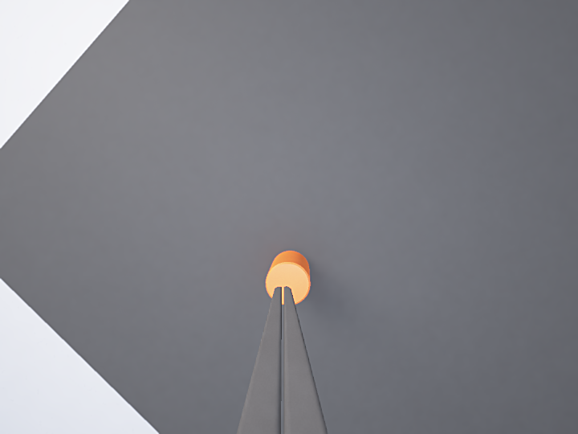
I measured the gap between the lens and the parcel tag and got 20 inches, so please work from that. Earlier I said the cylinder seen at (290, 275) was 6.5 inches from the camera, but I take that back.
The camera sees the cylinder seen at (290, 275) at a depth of 9 inches.
